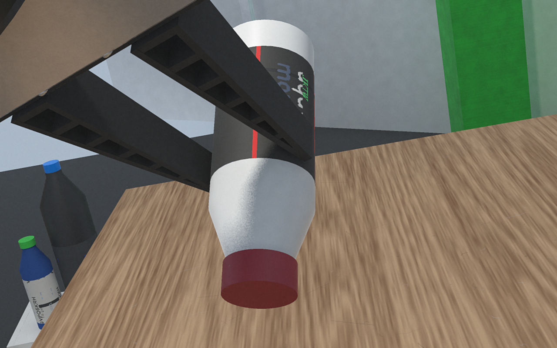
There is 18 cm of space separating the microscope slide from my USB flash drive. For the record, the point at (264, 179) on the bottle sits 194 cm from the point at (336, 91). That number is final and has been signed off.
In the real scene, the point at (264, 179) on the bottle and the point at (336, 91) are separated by 194 cm, point to point.
